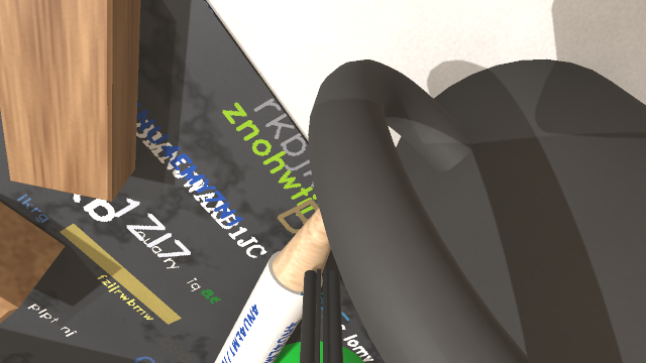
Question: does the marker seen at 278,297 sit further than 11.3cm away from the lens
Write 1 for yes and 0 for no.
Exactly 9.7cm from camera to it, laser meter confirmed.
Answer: 0

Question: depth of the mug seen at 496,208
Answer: The depth is 5.6cm.

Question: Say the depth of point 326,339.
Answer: It's 7.8cm away.

